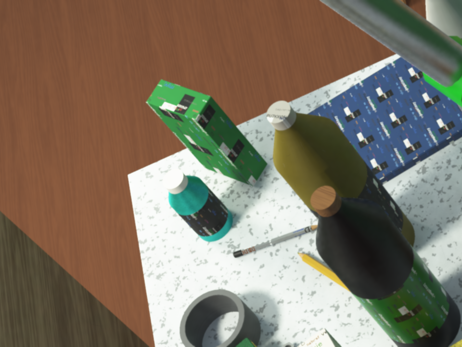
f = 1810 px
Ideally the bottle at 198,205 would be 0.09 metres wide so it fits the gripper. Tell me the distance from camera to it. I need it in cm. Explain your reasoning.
Physical span ≈ 5.1 cm
Opposite edges: (181, 217), (210, 190)
Apparent span = √((210 - 181)² + (217 - 190)²) = 40 px
Distance = focal length × physical span / apparent span = 1810 × 5.1 / 40 = 230.8 cm
